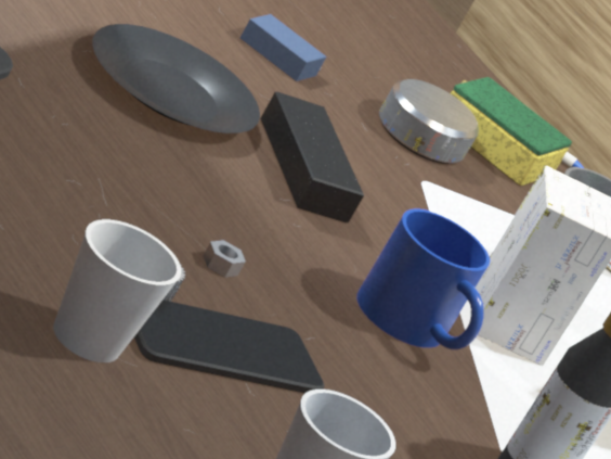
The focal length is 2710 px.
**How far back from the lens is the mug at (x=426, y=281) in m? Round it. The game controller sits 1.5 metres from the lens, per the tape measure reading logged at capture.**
About 2 metres

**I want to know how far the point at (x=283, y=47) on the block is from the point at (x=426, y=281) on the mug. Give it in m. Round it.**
About 0.4 metres

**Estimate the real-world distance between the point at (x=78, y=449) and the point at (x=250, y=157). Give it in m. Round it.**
About 0.5 metres

